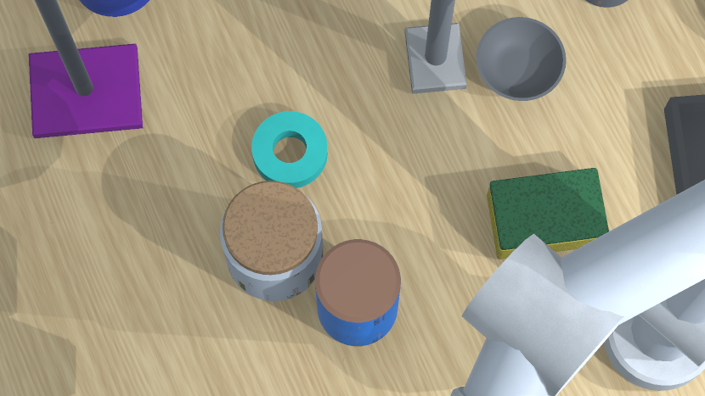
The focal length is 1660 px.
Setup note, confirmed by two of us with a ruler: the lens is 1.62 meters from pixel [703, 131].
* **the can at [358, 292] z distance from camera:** 1.46 meters
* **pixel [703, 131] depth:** 1.62 meters
